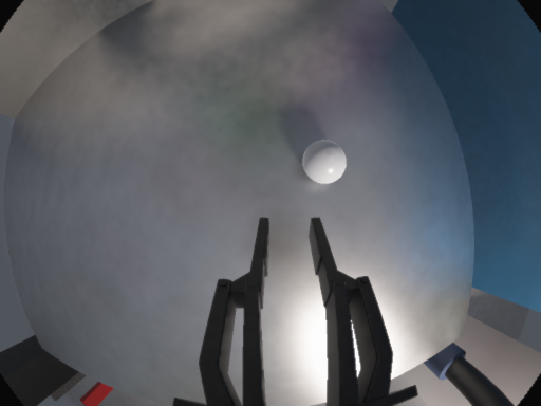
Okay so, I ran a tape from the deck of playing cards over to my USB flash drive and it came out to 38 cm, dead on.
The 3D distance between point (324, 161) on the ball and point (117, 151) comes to 29.9 cm.
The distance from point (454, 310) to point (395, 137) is 35 cm.
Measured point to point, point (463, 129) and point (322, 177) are 54.7 cm apart.
